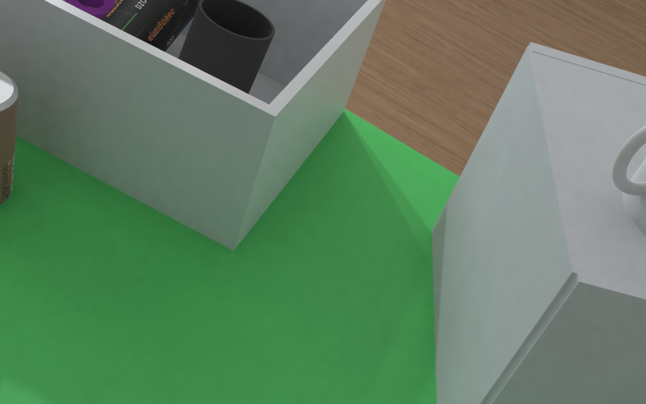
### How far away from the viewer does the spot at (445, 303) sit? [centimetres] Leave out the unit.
83.8

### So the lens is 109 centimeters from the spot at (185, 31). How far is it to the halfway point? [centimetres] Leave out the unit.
54.5

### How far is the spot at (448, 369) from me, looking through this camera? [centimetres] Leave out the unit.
77.8

